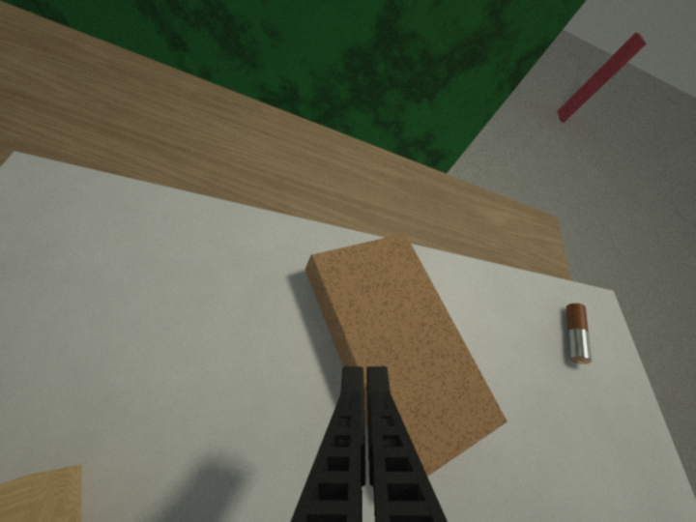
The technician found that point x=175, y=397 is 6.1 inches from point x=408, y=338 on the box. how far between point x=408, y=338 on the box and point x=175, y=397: 6.1 inches
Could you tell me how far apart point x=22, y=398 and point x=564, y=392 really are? 15.1 inches
